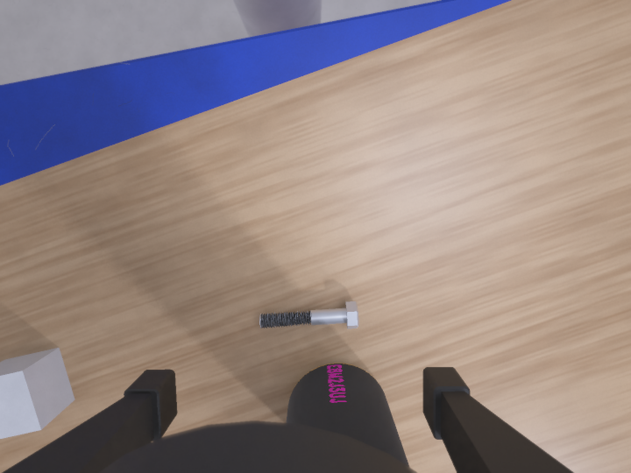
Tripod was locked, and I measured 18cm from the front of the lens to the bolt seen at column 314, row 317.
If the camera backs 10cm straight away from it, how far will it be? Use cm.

28cm

